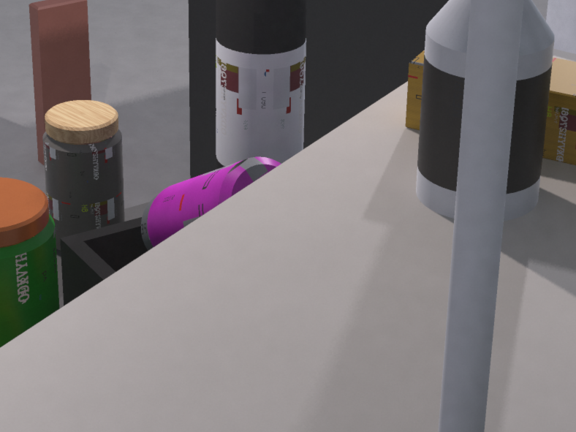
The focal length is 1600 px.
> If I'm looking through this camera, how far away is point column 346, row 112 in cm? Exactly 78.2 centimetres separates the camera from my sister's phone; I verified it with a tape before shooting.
It's roughly 295.2 cm from the lens.
